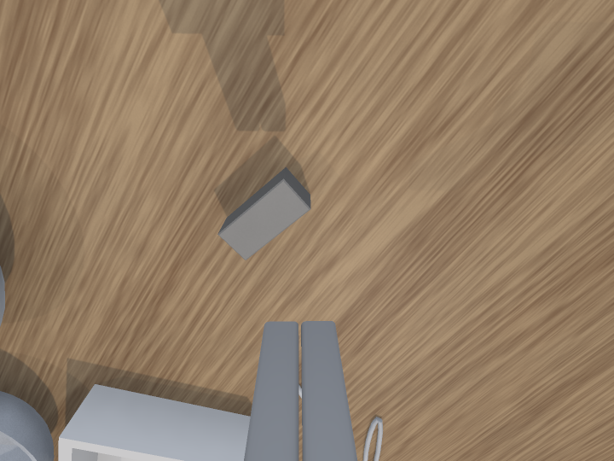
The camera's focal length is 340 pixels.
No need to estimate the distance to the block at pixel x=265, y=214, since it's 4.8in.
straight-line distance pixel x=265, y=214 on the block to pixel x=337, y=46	2.5in
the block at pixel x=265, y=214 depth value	4.8in
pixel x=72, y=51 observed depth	4.5in
